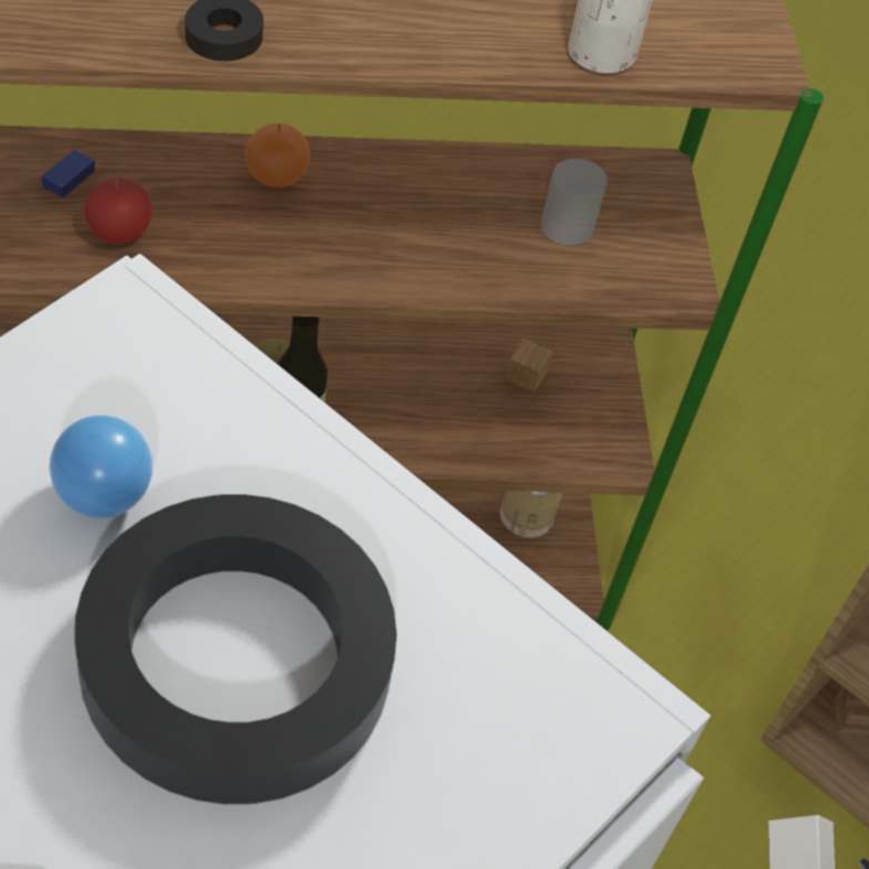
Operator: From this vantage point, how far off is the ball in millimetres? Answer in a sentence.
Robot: Relative to the camera, the ball sits at a depth of 590 mm.
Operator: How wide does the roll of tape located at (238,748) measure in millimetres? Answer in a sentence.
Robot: In reality, the roll of tape located at (238,748) is 112 mm wide.
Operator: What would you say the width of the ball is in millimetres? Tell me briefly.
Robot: For the ball, the width is 38 mm.
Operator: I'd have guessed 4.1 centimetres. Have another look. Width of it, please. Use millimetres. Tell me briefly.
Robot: The ball has a width of 38 mm.
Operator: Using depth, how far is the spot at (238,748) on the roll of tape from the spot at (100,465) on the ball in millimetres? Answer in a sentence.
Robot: Measured point to point, the spot at (238,748) on the roll of tape and the spot at (100,465) on the ball are 121 mm apart.
